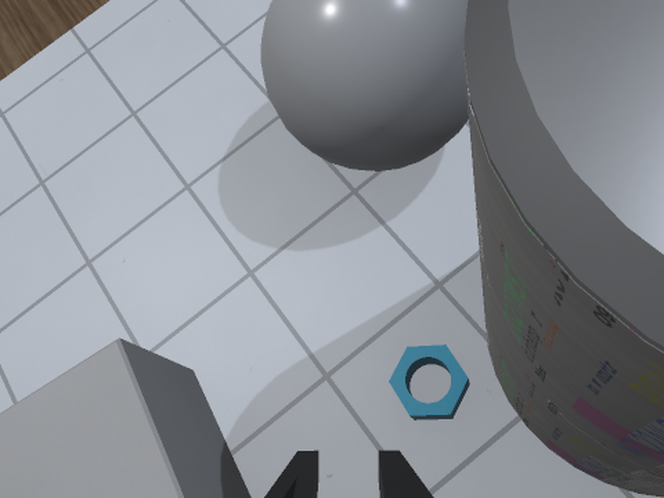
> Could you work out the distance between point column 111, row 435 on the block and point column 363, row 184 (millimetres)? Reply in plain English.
~92 mm
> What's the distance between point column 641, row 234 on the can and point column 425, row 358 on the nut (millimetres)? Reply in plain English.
Straight line: 107 mm.
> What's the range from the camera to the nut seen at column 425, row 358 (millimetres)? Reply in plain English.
148 mm or so.
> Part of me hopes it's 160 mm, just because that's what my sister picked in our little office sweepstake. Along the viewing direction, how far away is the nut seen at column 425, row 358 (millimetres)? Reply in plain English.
Approximately 148 mm.
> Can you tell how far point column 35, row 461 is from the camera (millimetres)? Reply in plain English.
Close to 129 mm.
